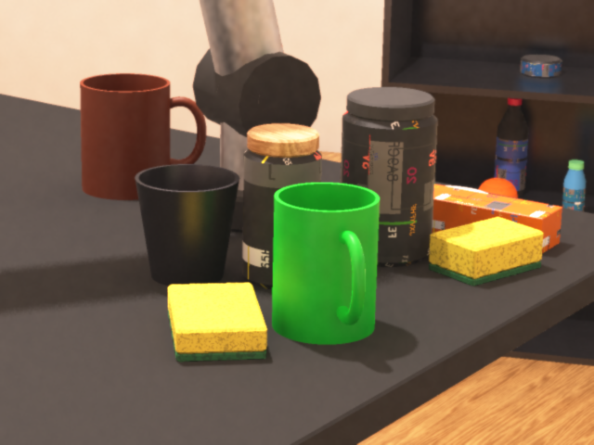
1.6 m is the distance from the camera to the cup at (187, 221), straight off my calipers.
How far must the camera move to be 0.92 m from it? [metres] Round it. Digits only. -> 0.68
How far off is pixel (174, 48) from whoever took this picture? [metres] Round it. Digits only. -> 6.06
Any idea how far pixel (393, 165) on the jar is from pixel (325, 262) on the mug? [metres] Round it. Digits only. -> 0.24
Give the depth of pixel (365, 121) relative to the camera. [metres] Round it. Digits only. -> 1.67
